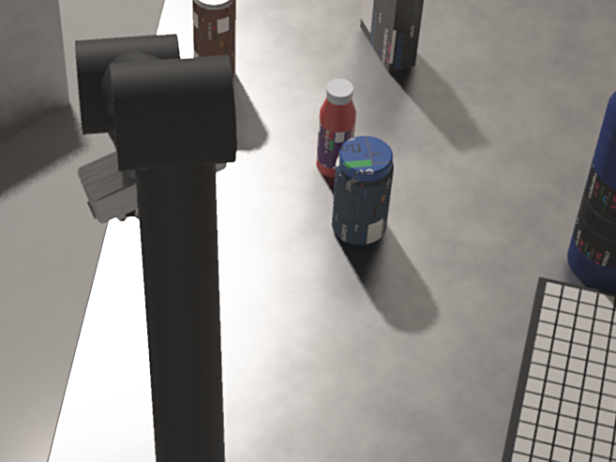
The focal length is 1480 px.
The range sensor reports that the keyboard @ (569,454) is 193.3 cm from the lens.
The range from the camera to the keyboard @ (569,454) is 193.3 cm.
